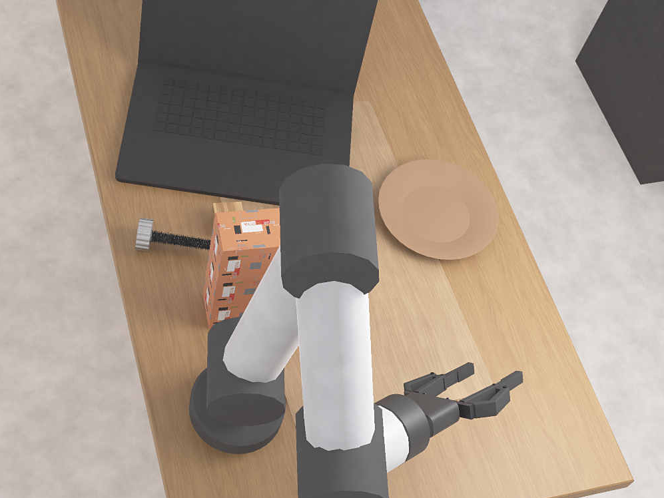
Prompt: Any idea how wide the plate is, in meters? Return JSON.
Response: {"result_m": 0.18}

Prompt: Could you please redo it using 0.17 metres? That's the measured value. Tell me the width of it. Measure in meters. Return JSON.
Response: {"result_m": 0.17}

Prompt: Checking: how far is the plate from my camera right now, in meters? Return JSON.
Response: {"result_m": 1.52}

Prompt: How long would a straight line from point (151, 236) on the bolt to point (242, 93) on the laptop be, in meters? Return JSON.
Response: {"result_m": 0.3}

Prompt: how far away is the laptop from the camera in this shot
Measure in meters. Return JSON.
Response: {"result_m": 1.58}

